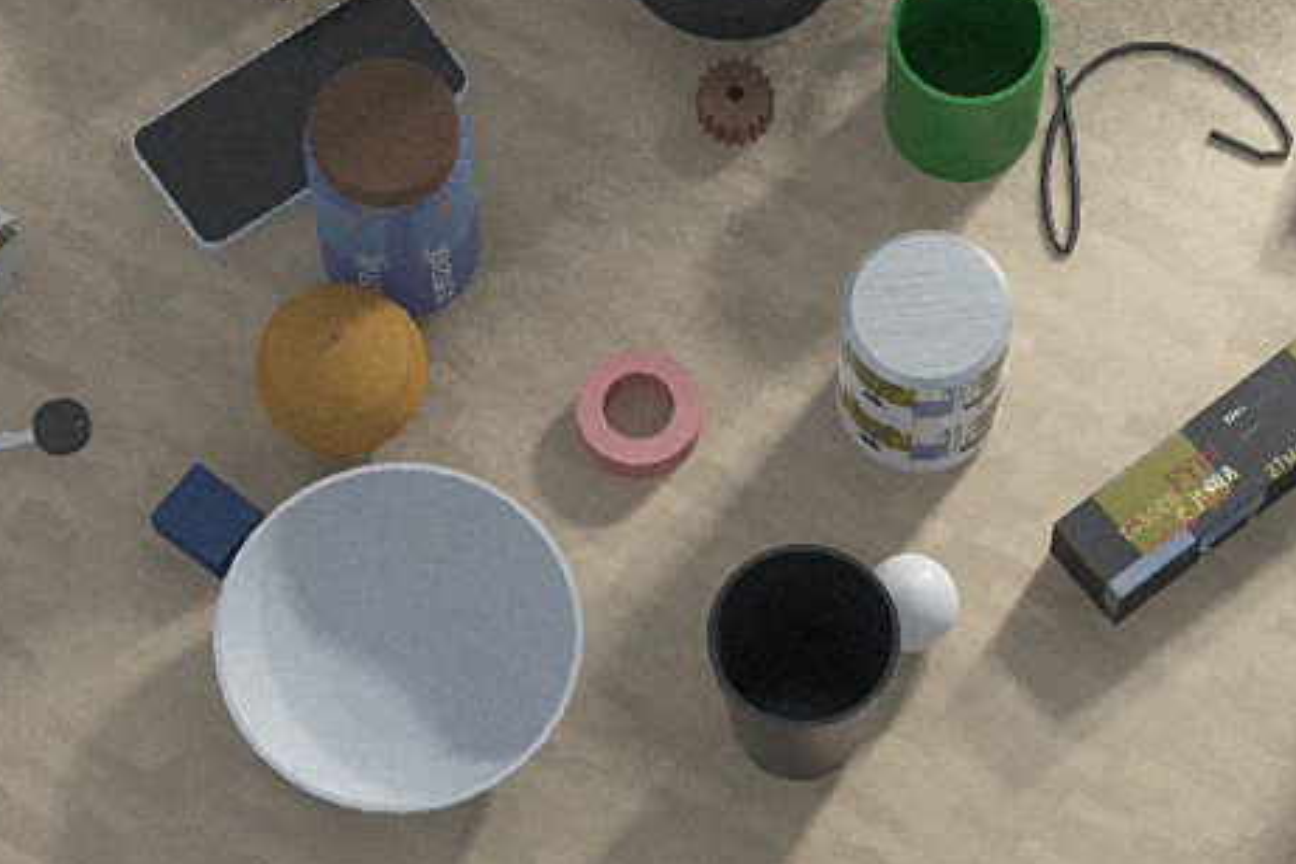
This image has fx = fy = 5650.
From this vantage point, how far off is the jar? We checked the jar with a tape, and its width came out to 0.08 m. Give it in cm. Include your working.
True size: about 8.0 cm (given)
Edges: (313, 198), (472, 176)
Size in the image = sqrt((472 - 313)^2 + (198 - 176)^2) = 161 px
Depth = focal length * true size / size in the image = 5650 * 8.0 / 161 = 280.7 cm
